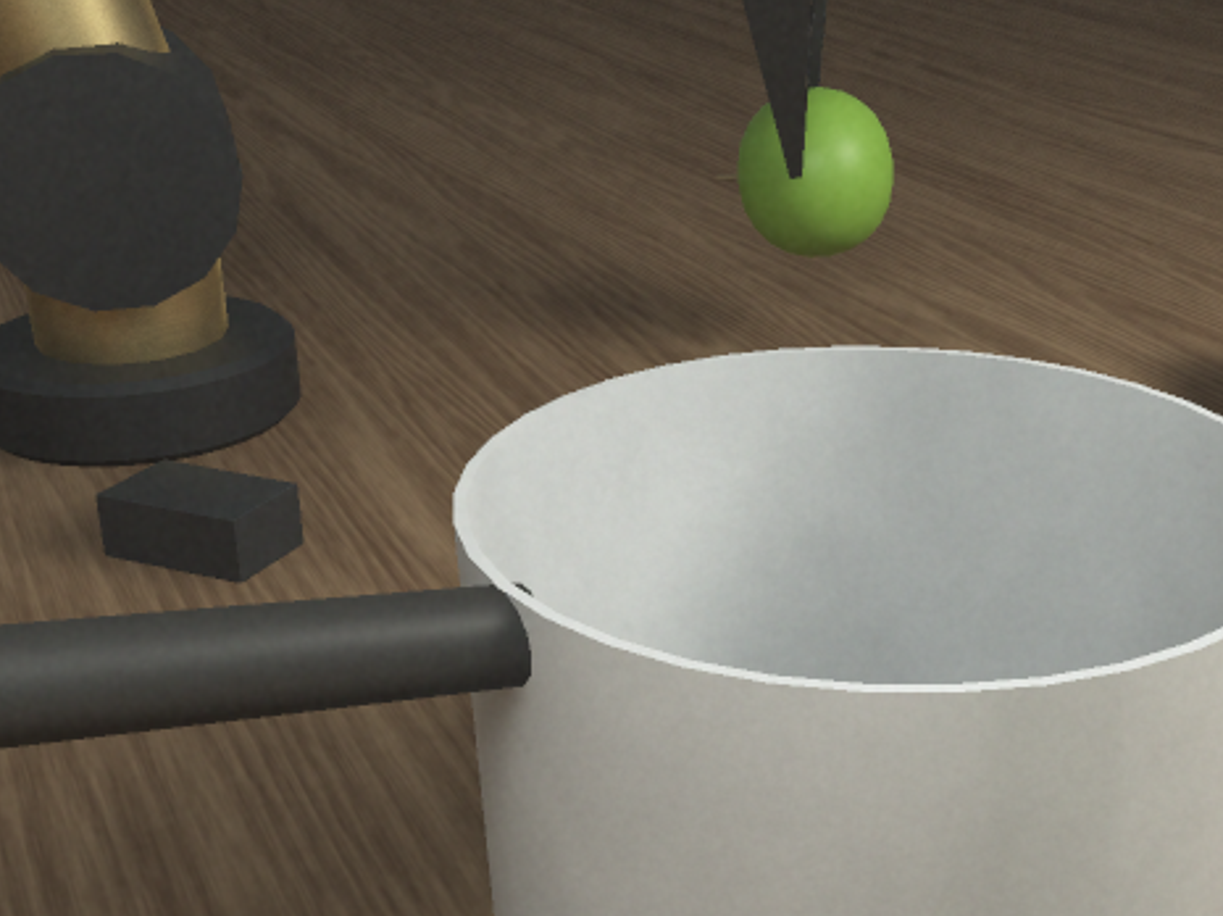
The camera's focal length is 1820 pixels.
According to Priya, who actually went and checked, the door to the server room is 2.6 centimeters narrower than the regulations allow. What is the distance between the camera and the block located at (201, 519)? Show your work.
Real span ≈ 7.1 cm
Opposite edges: (97, 502), (301, 539)
Span in the image = √((301 - 97)² + (539 - 502)²) = 207 px
Depth = focal length · real span / span in the image = 1820 · 7.1 / 207 = 62.4 cm
